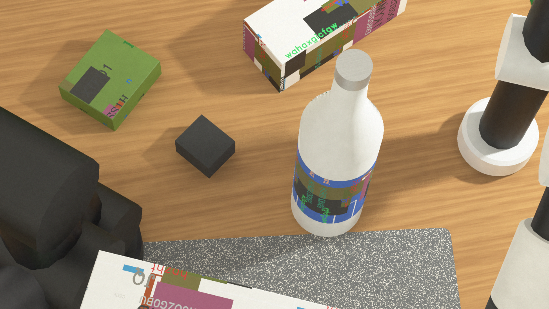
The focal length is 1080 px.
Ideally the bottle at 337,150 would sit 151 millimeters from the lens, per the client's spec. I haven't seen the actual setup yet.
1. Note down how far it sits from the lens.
944 millimeters
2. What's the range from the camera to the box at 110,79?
1161 millimeters
